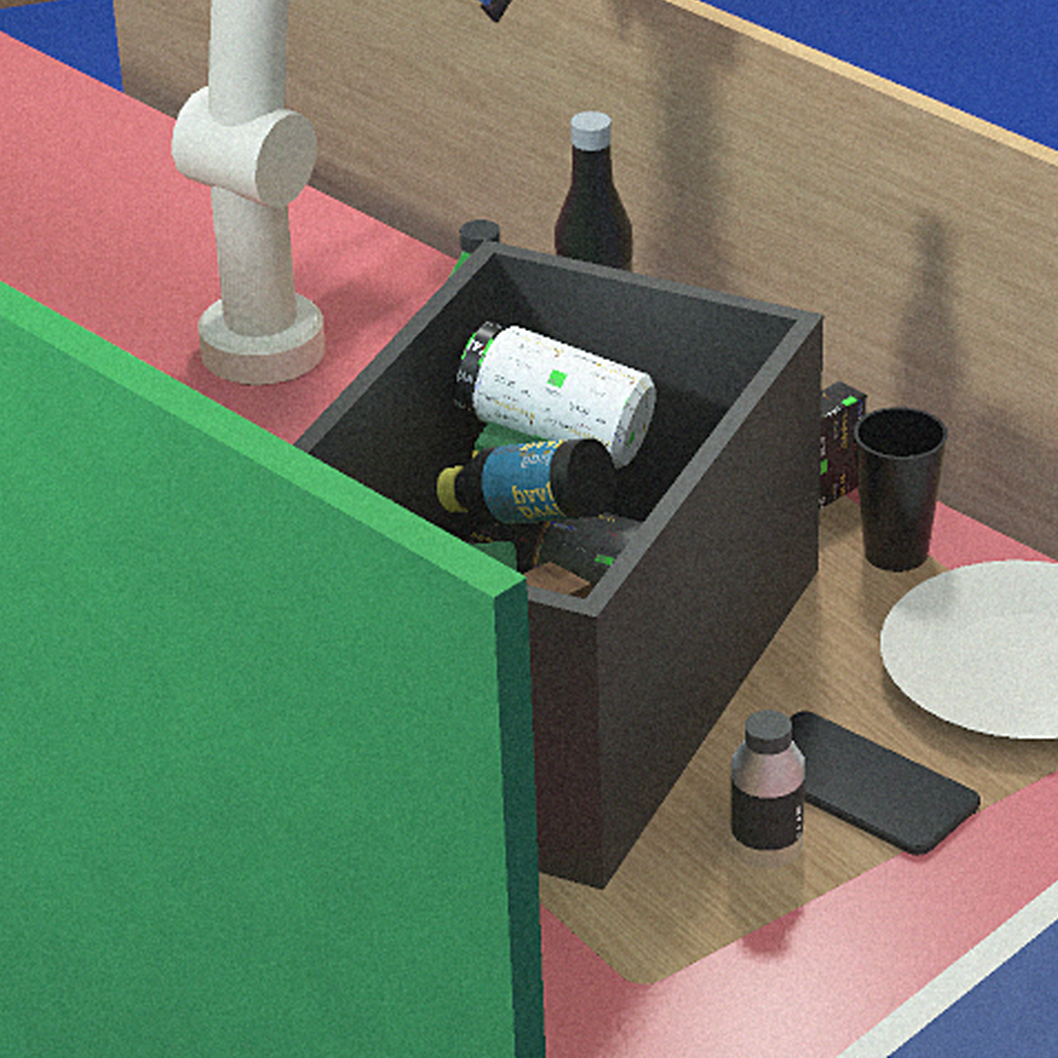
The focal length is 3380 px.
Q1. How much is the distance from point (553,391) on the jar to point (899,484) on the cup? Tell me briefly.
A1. The distance from point (553,391) on the jar to point (899,484) on the cup is 0.27 metres.

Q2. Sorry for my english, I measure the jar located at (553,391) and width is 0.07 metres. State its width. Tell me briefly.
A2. Edge to edge, the jar located at (553,391) spans 0.07 metres.

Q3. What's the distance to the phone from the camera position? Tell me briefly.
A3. The phone has a depth from the camera of 2.41 metres.

